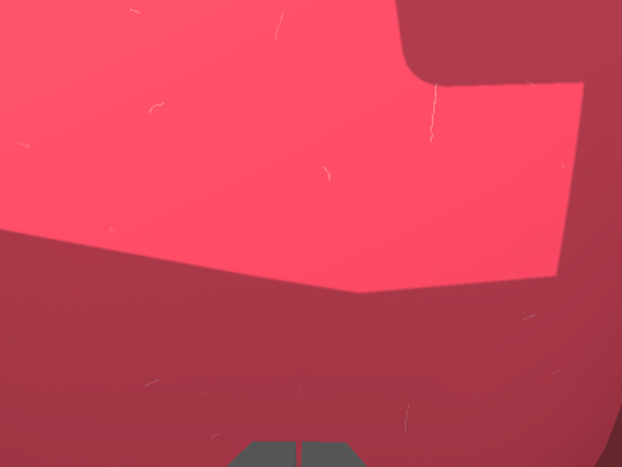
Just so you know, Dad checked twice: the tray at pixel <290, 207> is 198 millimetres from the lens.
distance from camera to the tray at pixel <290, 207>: 198 millimetres
